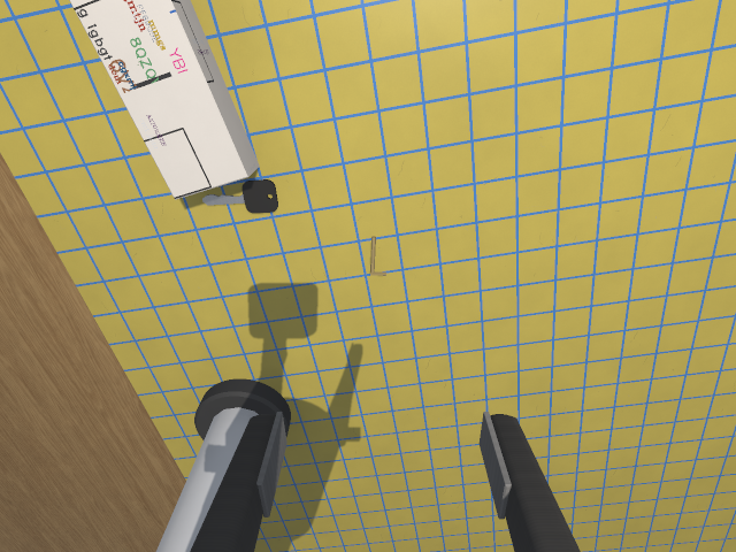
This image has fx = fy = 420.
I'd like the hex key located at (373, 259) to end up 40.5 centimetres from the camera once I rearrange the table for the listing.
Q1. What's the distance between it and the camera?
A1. The hex key located at (373, 259) sits 33.9 centimetres from the camera.

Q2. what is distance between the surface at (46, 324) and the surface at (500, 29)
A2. Measured in 3D, the distance from the surface at (46, 324) to the surface at (500, 29) is 137.6 centimetres.

